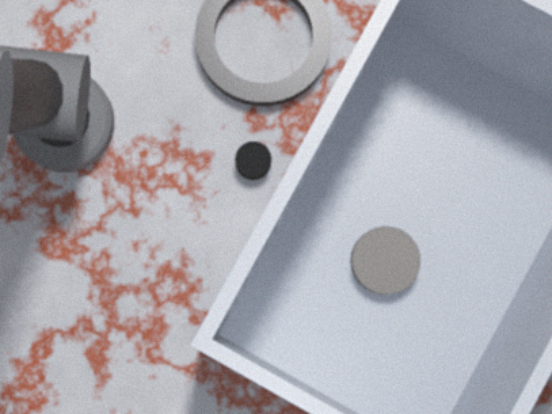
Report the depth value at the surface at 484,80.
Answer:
It's roughly 116.4 centimeters from the lens.
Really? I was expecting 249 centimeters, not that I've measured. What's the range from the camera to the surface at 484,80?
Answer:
Close to 116.4 centimeters.
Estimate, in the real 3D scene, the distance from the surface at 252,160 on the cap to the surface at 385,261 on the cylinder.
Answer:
Approximately 12.5 centimeters.
